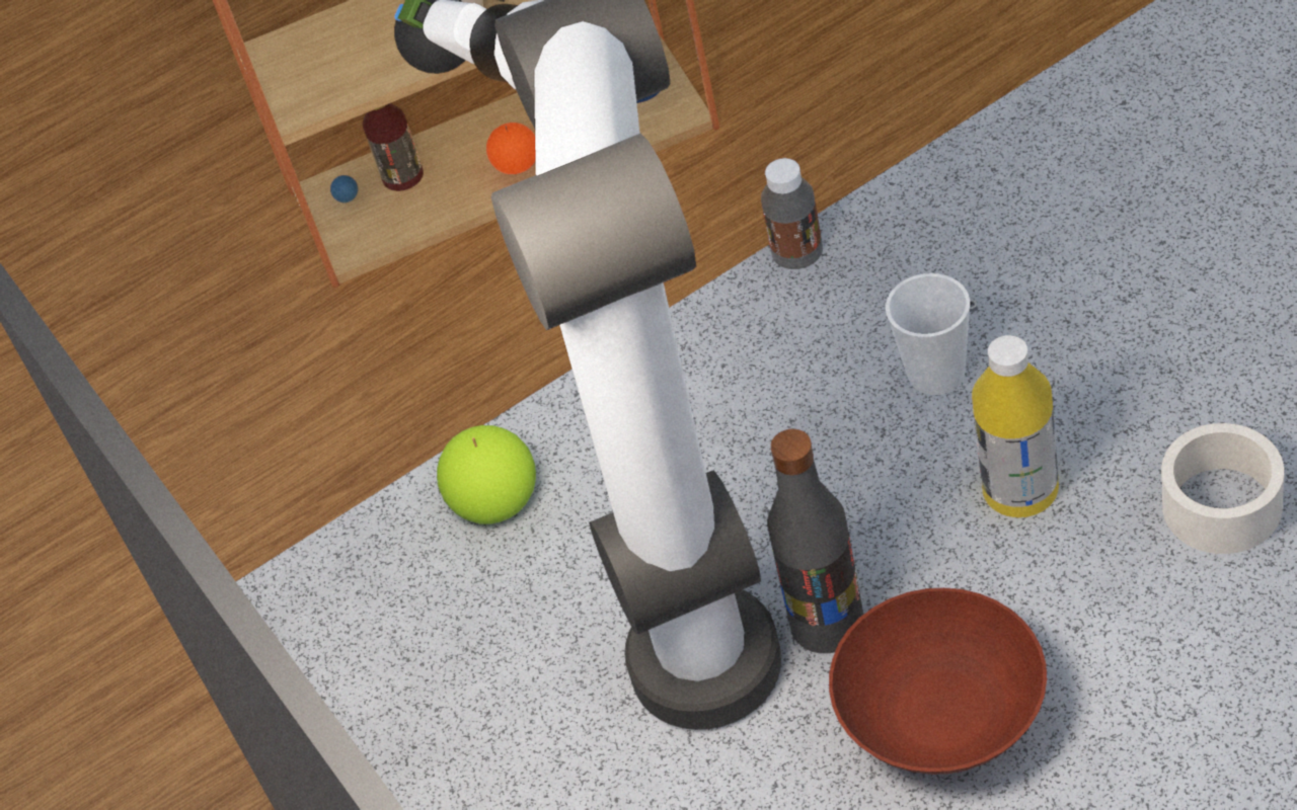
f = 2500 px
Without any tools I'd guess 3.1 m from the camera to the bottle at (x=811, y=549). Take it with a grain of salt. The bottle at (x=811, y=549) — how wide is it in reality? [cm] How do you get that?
Depth ~ 188.6 cm
Endpoints: (772, 549), (848, 532)
Apparent span = sqrt((848 - 772)**2 + (549 - 532)**2) = 78 px
Actual span = depth * apparent span / focal length = 188.6 * 78 / 2500 = 5.9 cm
